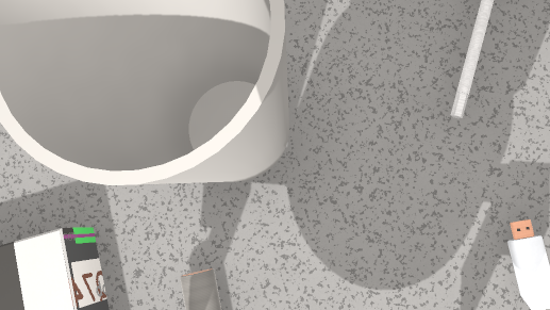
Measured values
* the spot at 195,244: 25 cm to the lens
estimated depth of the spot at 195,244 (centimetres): 25
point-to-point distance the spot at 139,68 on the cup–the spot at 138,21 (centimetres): 2.4
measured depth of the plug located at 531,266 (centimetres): 22
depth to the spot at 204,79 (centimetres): 24.4
